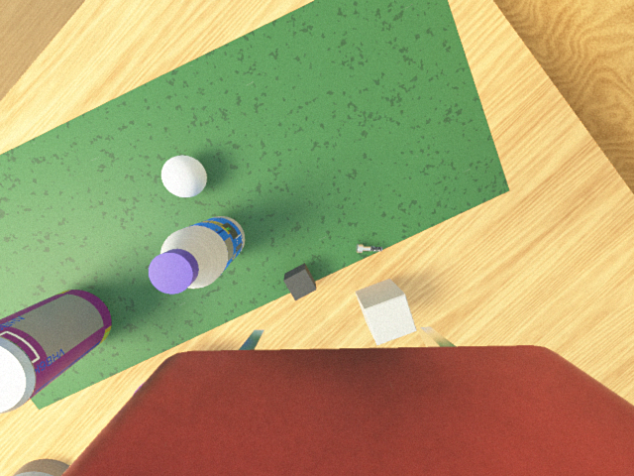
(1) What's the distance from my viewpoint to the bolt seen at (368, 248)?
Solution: 342 mm.
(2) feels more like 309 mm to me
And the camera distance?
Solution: 342 mm.
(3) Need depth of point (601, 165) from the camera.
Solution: 350 mm.
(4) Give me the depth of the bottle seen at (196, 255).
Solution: 221 mm.
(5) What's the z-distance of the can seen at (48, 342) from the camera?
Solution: 262 mm.
